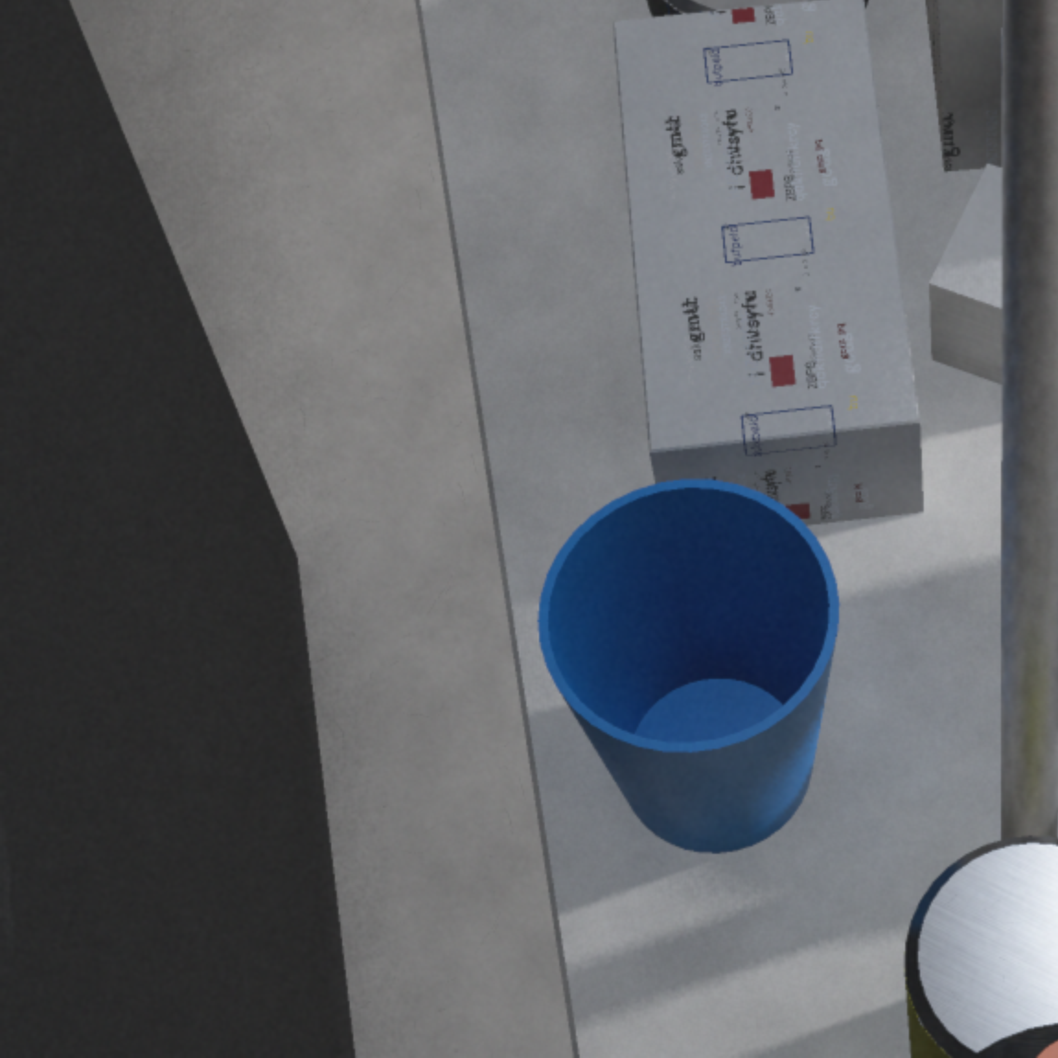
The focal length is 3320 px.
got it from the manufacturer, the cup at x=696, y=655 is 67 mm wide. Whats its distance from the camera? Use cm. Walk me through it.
True span ≈ 6.7 cm, as given
Endpoints: (540, 636), (826, 688)
Span in pixels = sqrt((826 - 540)^2 + (688 - 636)^2) = 291 px
Distance from the camera = focal length * true span / span in pixels = 3320 * 6.7 / 291 = 76.4 cm
